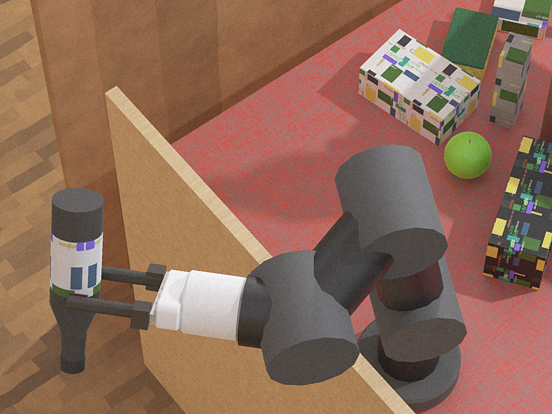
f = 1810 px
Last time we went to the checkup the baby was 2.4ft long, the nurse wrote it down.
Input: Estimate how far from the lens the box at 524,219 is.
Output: 8.2ft
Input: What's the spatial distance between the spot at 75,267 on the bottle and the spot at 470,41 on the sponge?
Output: 3ft
